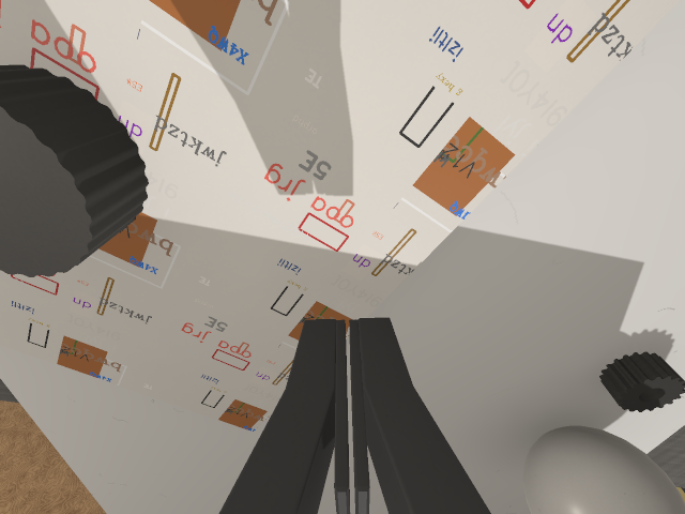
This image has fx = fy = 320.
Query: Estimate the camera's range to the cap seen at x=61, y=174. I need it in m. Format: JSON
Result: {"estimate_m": 0.067}
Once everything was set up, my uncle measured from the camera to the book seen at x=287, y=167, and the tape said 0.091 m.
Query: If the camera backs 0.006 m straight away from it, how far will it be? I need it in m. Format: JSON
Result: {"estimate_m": 0.097}
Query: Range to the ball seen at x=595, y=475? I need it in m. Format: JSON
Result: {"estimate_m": 0.141}
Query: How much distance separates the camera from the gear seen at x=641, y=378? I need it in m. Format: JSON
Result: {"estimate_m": 0.138}
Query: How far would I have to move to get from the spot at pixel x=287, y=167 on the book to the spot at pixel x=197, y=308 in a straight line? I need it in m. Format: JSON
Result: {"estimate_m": 0.069}
